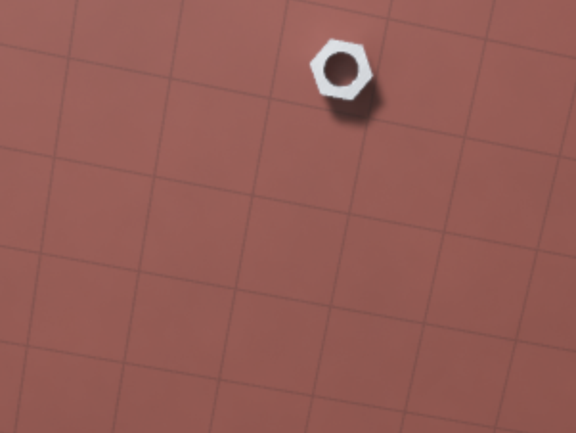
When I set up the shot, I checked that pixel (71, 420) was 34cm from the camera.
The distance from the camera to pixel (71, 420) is 34cm.
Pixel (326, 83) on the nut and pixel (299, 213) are 5cm apart.
